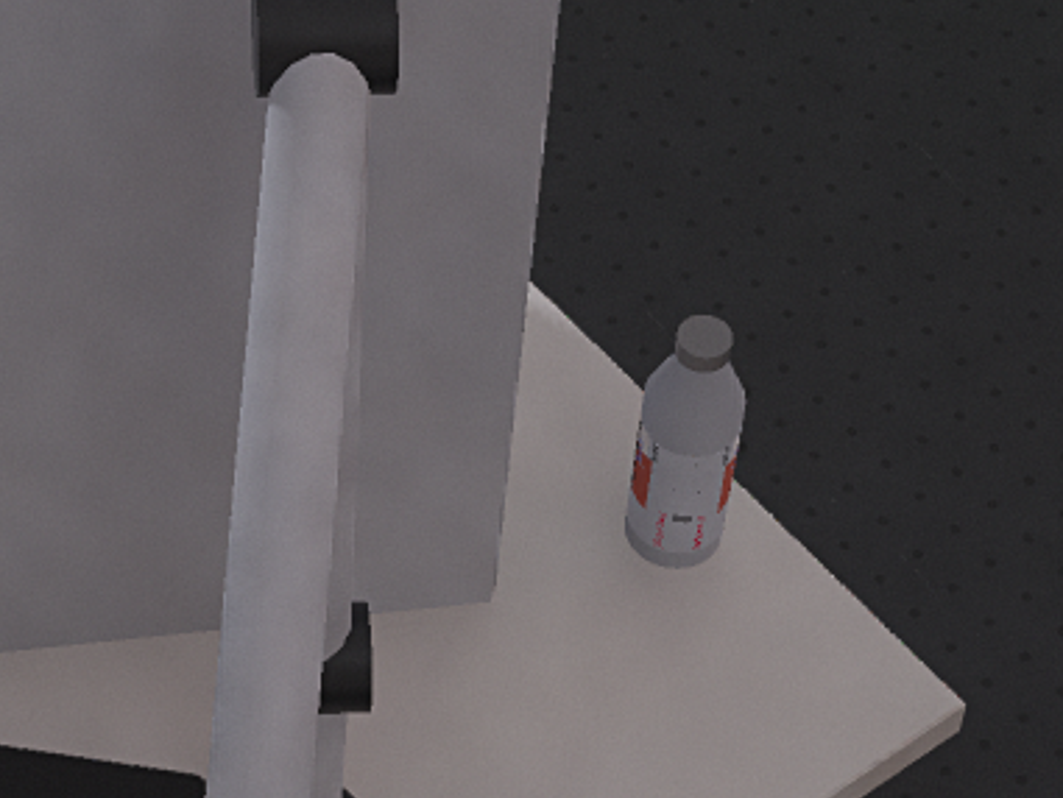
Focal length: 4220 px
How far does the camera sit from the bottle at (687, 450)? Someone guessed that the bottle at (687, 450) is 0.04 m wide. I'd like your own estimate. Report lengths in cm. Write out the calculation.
True span: about 5.2 cm
Edge pixels: (640, 433), (733, 449)
Span in the image = sqrt((733 - 640)^2 + (449 - 433)^2) = 94 px
Distance = focal length * true span / span in the image = 4220 * 5.2 / 94 = 233.4 cm
